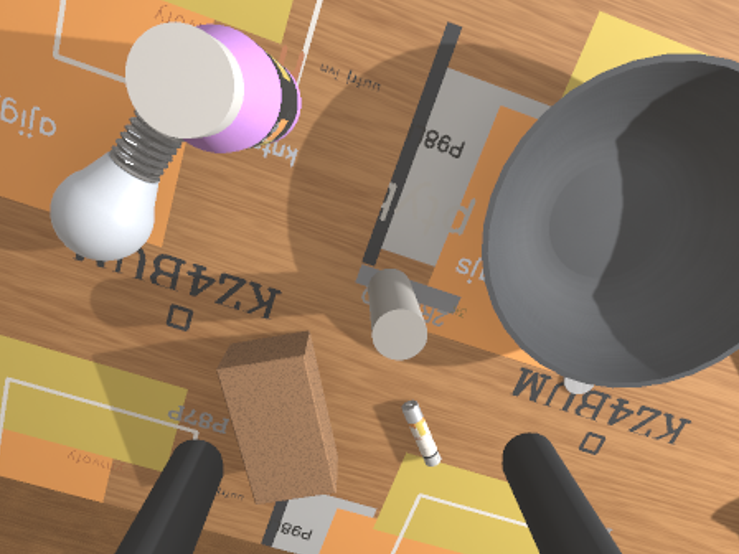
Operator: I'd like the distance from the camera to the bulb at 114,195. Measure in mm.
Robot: 227 mm
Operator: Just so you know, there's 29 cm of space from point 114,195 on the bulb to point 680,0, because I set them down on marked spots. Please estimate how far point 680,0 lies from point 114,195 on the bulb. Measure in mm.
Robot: 290 mm
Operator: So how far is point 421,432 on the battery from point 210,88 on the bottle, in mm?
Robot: 237 mm
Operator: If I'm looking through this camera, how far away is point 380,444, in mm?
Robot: 320 mm
